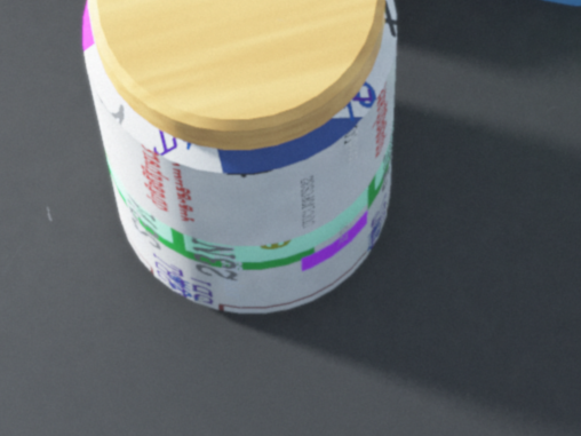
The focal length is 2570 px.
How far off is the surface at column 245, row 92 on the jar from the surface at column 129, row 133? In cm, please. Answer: about 3.4 centimeters
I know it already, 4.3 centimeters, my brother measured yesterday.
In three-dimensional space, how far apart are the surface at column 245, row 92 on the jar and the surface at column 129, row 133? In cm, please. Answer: 4.3 centimeters
